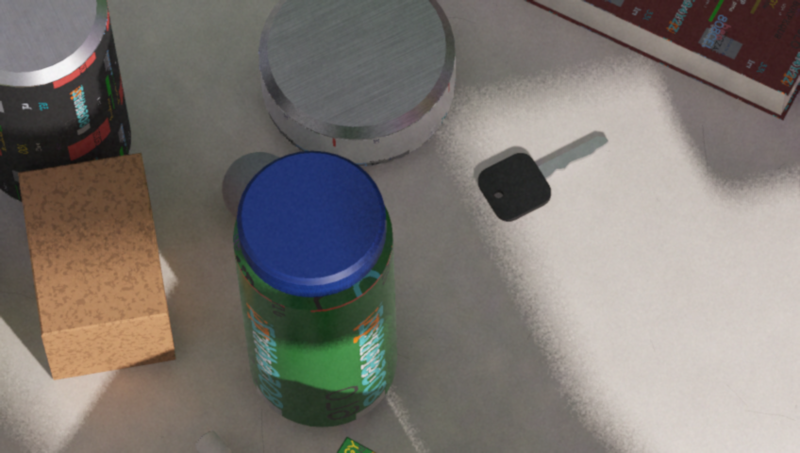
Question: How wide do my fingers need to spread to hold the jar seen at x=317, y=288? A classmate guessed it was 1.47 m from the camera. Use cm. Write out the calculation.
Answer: Depth ~ 132.3 cm
Opposite edges: (240, 292), (393, 286)
Size in the image = sqrt((393 - 240)**2 + (292 - 286)**2) = 153 px
Focal length ~ 3360 px
Actual size = depth * size in the image / focal length = 132.3 * 153 / 3360 = 6.0 cm
